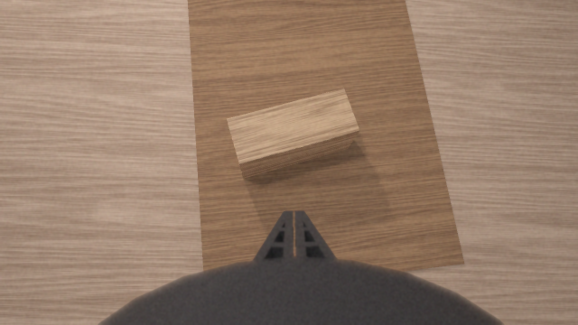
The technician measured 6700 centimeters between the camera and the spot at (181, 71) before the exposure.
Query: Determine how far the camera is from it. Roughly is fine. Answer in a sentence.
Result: It looks closer to 46 centimeters, so I'd double-check that 6700 centimeters.
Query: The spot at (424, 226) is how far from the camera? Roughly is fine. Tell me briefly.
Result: Close to 43 centimeters.
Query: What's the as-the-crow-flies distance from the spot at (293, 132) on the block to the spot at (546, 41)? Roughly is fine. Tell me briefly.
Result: My estimate is 38 centimeters.
